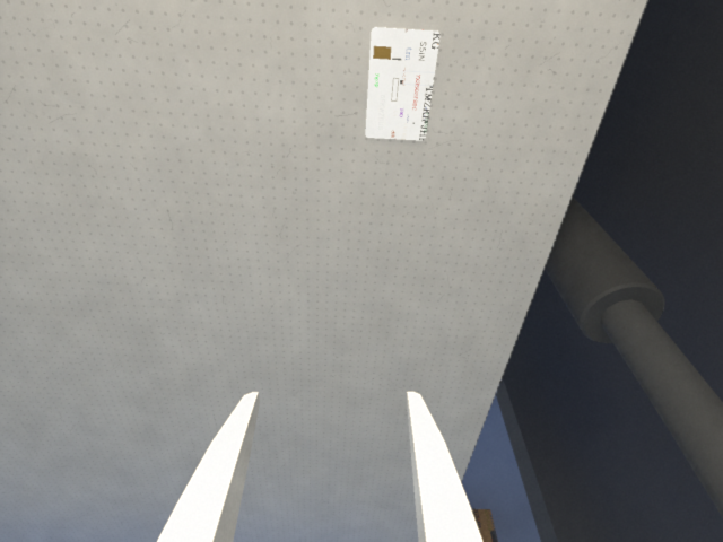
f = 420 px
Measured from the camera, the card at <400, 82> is 350 millimetres away.
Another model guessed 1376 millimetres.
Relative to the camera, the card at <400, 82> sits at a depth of 350 millimetres.
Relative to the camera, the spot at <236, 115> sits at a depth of 367 millimetres.
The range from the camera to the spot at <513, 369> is 1344 millimetres.
